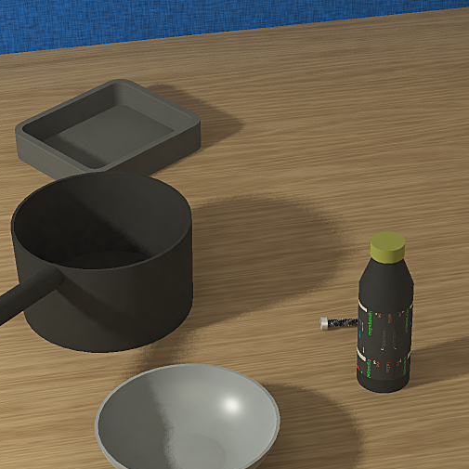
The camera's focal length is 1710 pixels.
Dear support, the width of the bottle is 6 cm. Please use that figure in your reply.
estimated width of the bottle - 6 cm
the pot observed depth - 222 cm
